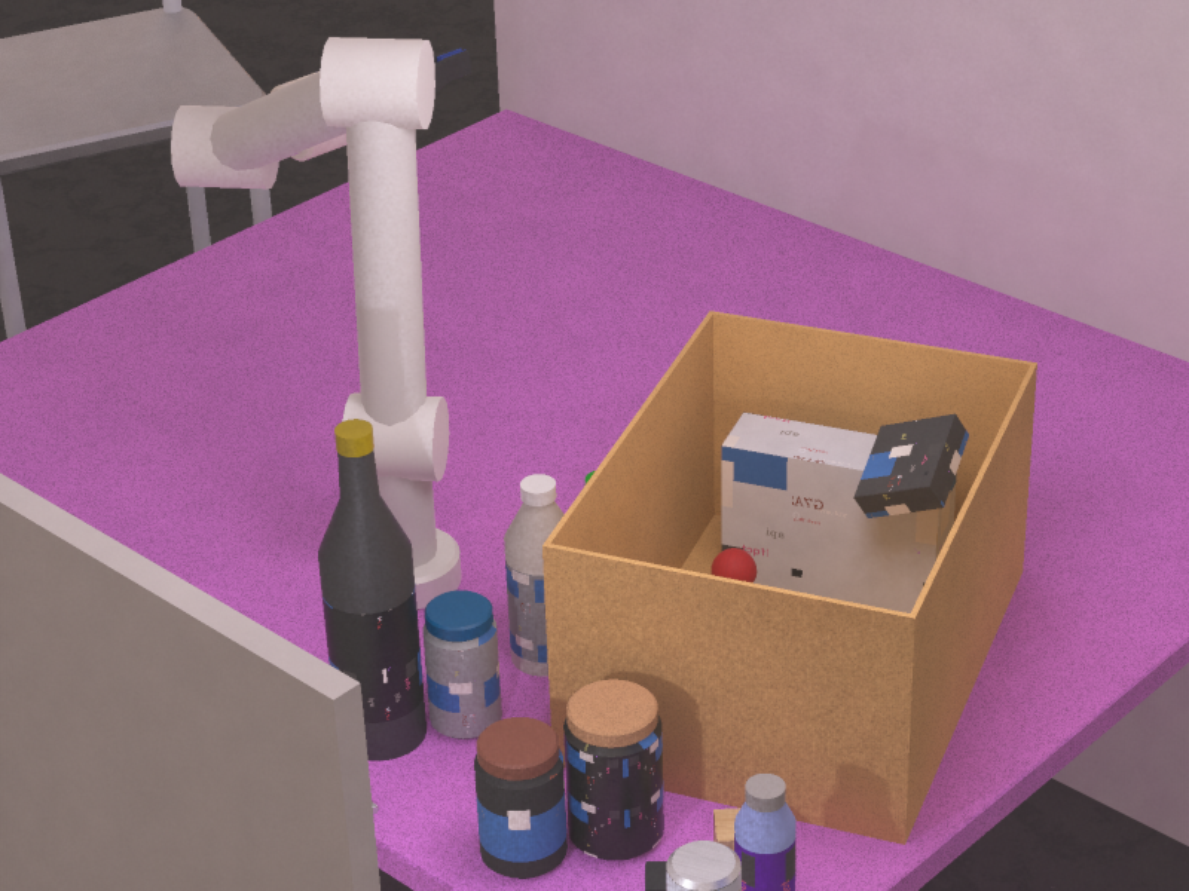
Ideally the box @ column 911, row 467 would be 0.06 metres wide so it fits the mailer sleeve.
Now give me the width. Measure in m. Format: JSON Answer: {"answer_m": 0.08}
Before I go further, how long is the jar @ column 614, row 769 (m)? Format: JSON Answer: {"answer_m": 0.14}
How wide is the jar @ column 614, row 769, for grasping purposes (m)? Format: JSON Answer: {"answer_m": 0.07}
